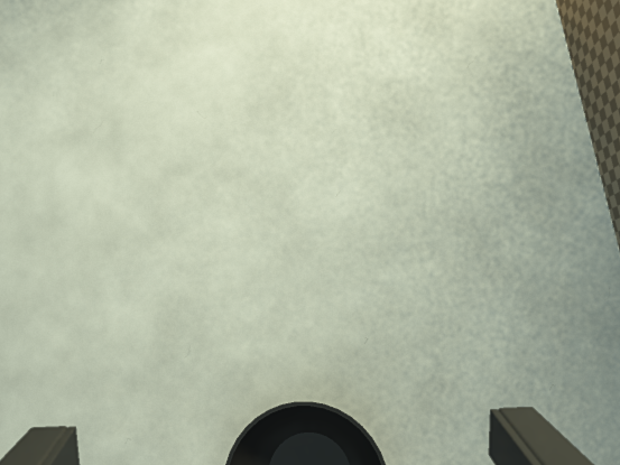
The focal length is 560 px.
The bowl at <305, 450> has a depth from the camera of 0.435 m.
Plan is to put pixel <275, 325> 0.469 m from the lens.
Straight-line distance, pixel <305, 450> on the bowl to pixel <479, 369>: 0.148 m.
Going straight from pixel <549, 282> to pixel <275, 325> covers 0.22 m.
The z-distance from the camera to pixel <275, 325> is 0.457 m.
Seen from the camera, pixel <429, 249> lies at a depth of 0.456 m.
